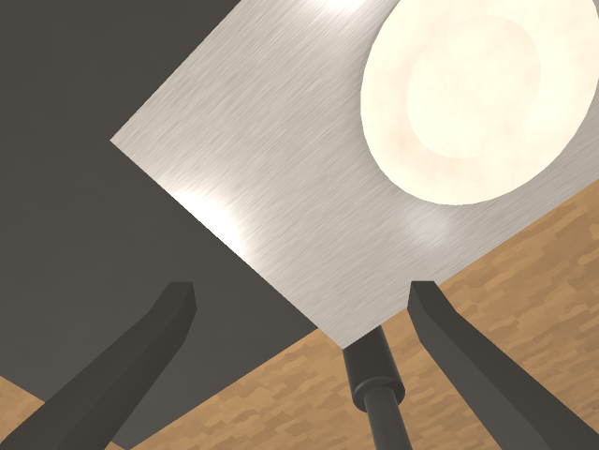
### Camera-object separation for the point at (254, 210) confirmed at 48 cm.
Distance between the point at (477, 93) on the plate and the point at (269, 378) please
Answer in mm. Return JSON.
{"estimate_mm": 1444}

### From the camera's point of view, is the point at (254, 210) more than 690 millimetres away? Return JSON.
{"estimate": false}

